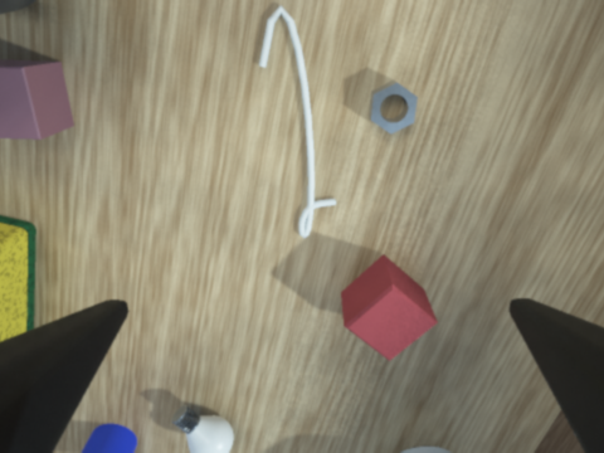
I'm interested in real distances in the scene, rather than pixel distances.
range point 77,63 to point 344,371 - 0.21m
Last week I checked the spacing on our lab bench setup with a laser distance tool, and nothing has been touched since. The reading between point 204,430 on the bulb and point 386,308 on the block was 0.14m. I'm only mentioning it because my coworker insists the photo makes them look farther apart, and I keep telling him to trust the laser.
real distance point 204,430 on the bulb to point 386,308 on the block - 0.14m
